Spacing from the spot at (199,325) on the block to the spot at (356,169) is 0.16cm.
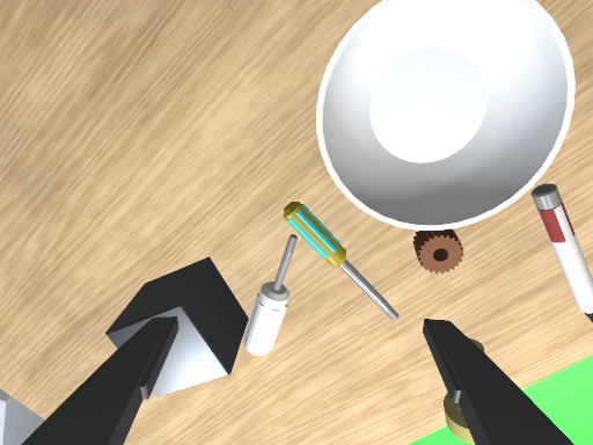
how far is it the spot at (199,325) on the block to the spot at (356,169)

That 0.16cm doesn't fit this picture. I'd estimate 12.1cm.

